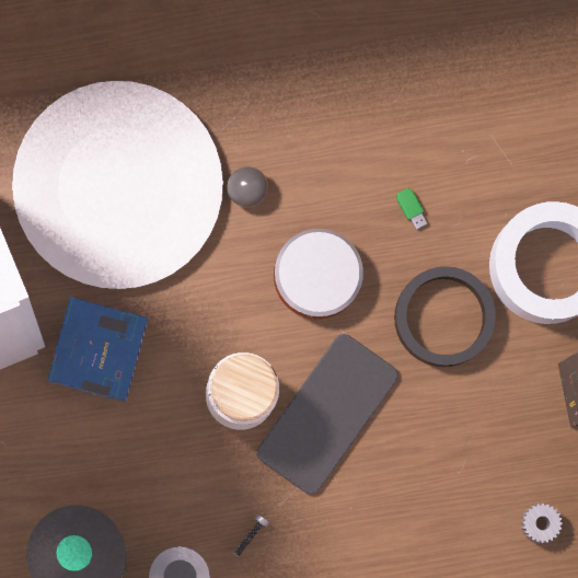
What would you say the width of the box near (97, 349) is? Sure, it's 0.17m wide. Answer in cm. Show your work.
Real size = 17.0 cm (from the question)
Answer: 17.0 cm
